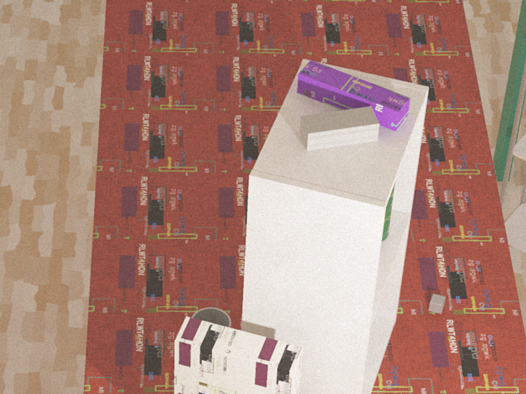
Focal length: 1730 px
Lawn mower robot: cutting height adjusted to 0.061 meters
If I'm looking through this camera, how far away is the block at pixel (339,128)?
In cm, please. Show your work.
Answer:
True span ≈ 5.4 cm
Edge pixels: (337, 111), (341, 145)
Span in pixels = √((341 − 337)² + (145 − 111)²) = 34 px
Depth = focal length × true span / span in pixels = 1730 × 5.4 / 34 = 274.8 cm
